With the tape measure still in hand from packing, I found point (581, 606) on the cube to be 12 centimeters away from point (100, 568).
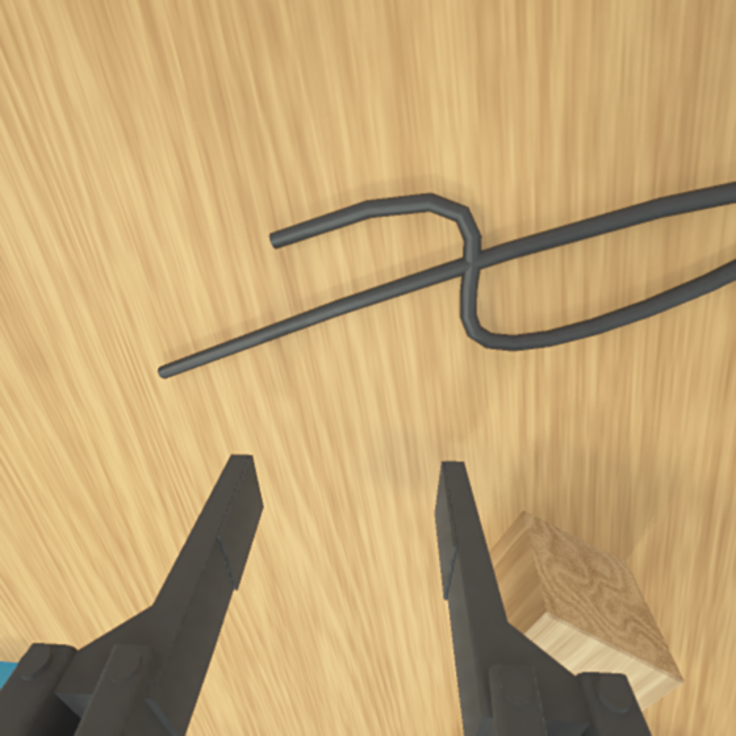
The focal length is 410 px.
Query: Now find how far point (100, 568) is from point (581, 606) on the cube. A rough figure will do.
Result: The direct distance between point (581, 606) on the cube and point (100, 568) works out to 12 centimeters.
